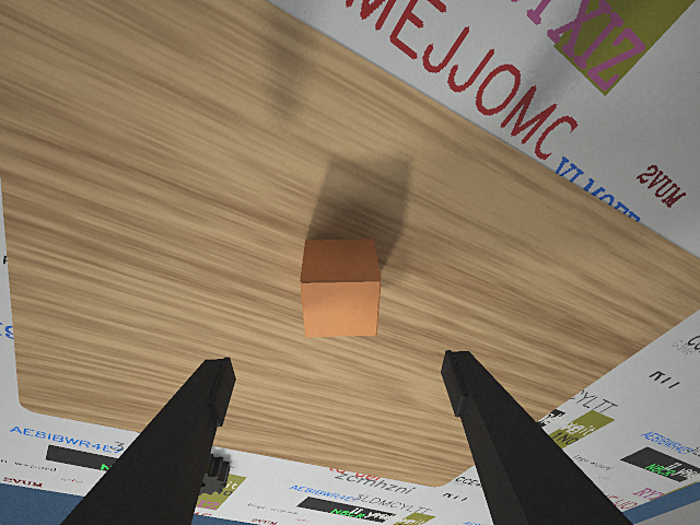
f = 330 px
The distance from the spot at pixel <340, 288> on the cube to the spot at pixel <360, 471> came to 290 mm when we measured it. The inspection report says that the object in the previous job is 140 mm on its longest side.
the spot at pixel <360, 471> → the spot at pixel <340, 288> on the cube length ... 290 mm
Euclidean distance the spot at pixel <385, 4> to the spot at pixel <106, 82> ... 120 mm
